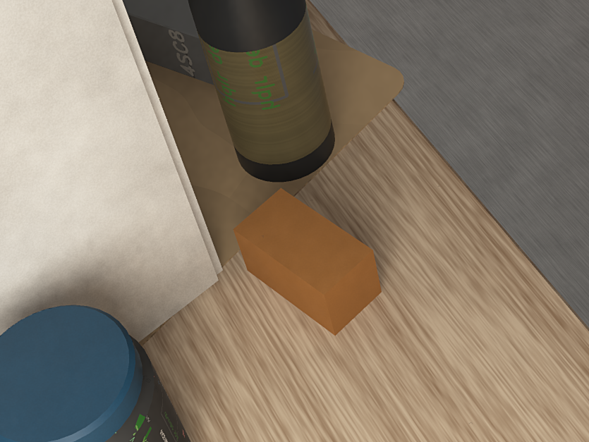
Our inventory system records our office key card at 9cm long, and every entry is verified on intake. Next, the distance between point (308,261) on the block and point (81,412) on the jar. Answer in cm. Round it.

approx 15cm

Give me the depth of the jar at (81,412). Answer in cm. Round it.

That's 47cm.

